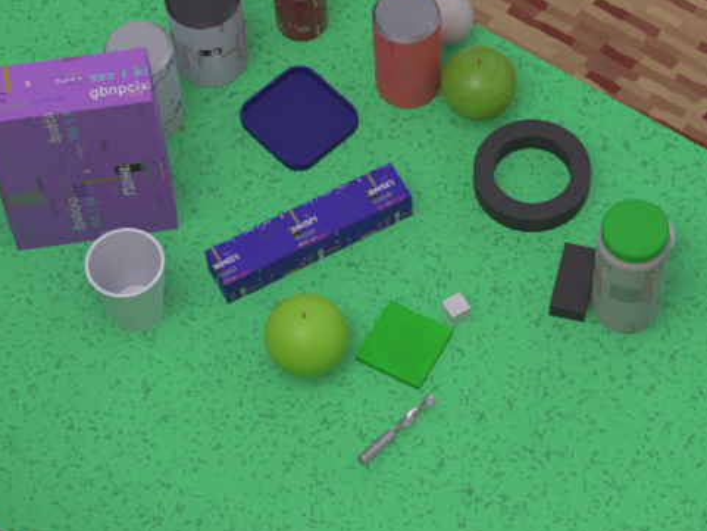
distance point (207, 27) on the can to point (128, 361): 1ft
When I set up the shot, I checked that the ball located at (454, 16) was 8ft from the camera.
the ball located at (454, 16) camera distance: 8ft
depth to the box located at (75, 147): 7ft
